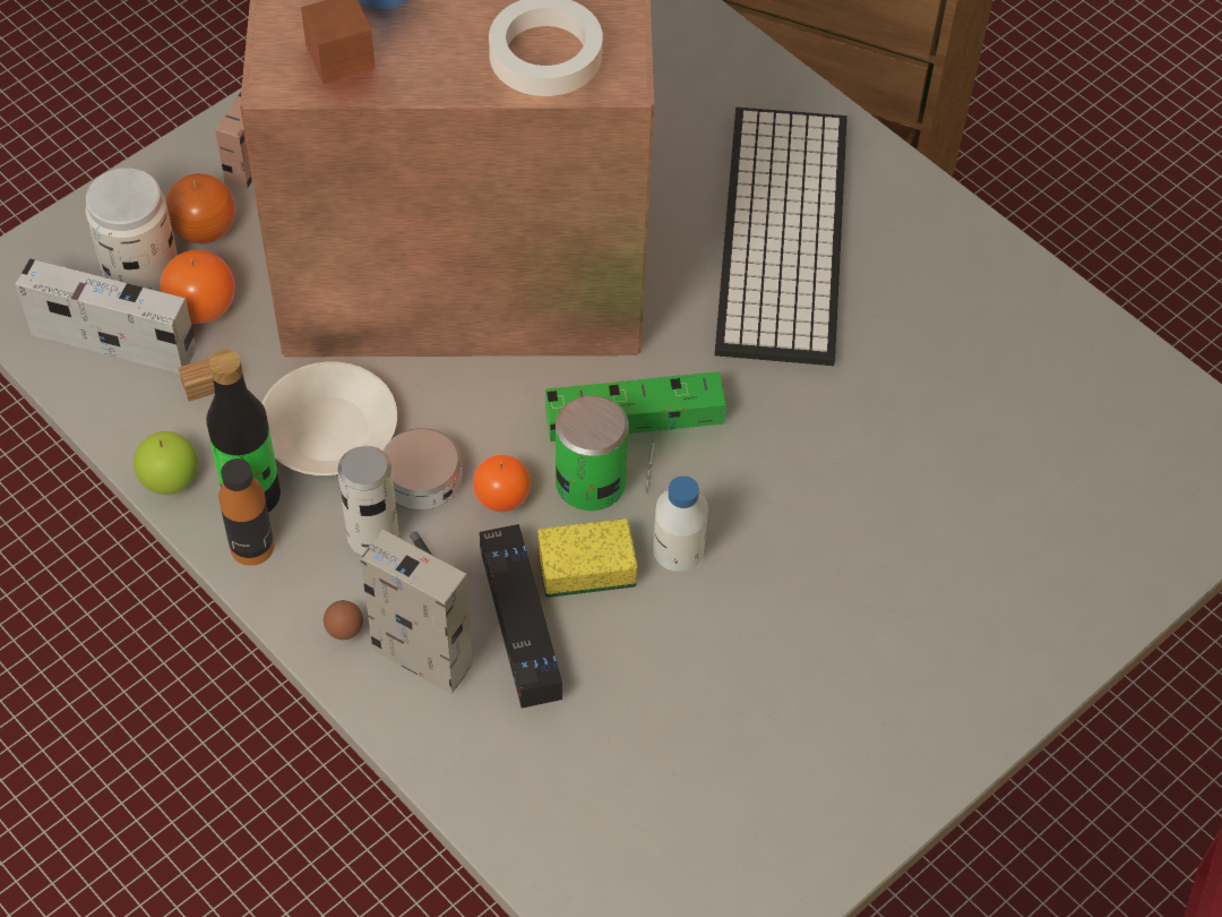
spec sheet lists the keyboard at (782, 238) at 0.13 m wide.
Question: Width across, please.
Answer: 0.13 m

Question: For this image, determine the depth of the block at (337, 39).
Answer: 2.13 m

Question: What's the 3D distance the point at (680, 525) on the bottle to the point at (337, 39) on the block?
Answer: 0.59 m

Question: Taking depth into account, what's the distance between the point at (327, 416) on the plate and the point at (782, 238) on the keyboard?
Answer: 0.56 m

